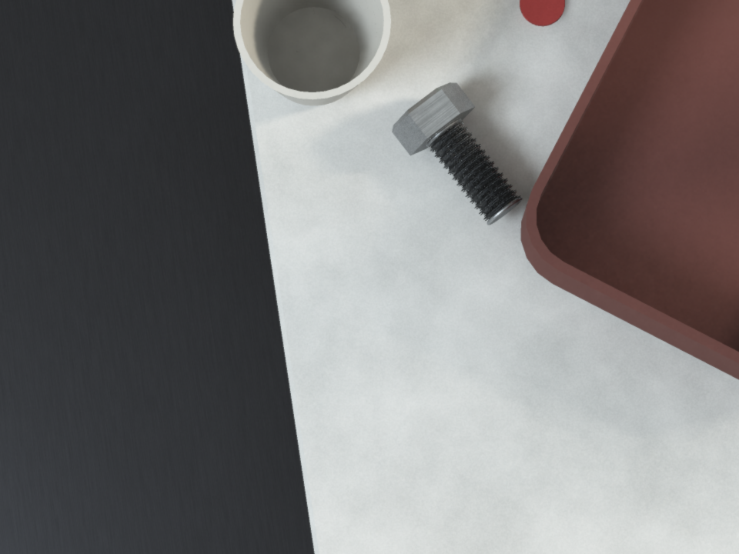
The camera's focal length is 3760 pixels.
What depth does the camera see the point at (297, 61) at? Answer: approximately 5.5 ft
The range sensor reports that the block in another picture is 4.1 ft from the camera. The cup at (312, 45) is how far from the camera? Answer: approximately 5.5 ft
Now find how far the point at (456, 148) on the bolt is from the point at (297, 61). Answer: approximately 0.3 ft
